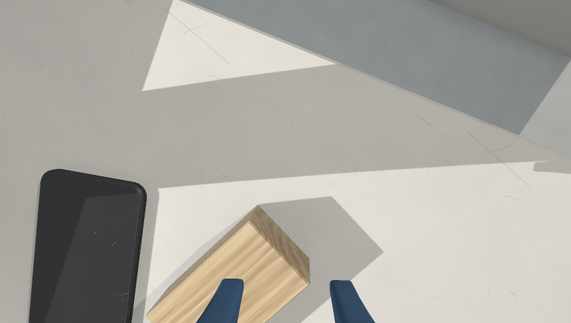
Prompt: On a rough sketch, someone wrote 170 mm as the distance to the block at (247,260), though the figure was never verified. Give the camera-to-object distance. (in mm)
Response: About 199 mm.

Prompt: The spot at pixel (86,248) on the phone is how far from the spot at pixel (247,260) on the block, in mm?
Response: About 119 mm apart.

